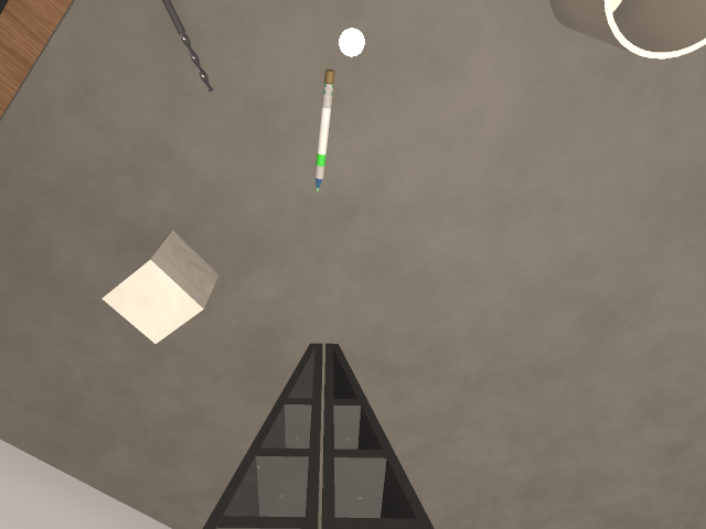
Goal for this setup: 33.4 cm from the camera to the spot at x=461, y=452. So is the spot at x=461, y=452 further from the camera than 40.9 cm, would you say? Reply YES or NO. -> YES
